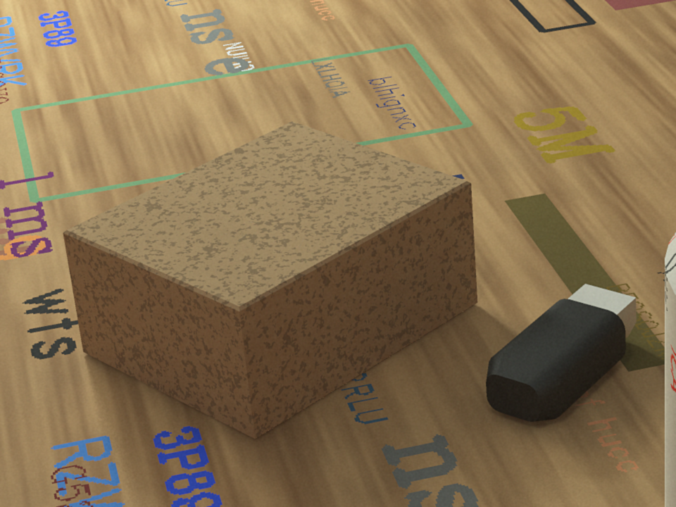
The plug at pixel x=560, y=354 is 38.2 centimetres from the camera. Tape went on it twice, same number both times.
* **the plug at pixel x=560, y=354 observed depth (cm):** 38.2
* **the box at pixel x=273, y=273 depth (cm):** 38.2
